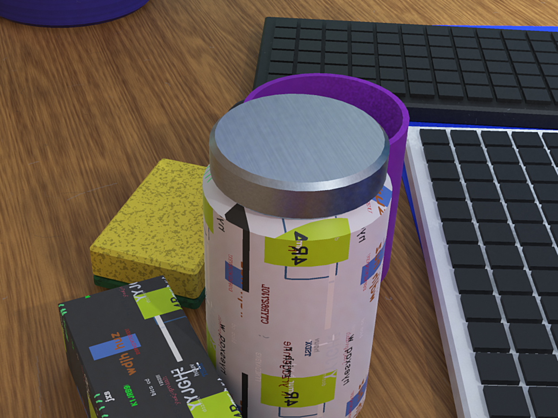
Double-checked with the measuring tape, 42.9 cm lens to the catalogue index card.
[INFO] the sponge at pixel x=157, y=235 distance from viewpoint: 42.2 cm
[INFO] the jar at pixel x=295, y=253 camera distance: 28.5 cm
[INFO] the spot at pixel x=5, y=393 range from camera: 37 cm
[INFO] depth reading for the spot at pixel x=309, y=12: 71 cm
